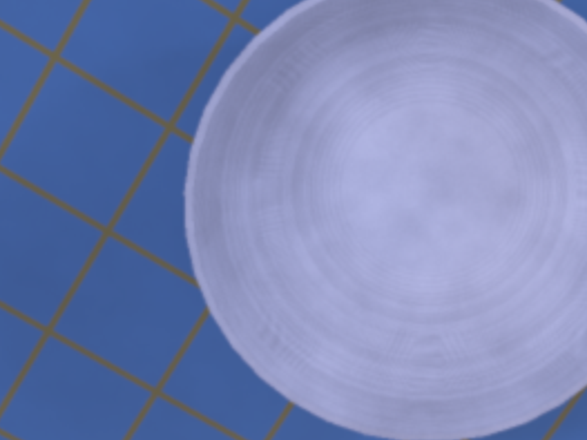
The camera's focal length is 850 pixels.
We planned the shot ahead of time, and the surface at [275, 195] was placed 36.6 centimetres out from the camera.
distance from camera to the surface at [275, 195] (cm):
36.6
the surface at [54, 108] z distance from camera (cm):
38.7
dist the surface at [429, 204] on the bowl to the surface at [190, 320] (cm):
12.1
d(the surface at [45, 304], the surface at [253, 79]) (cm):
15.2
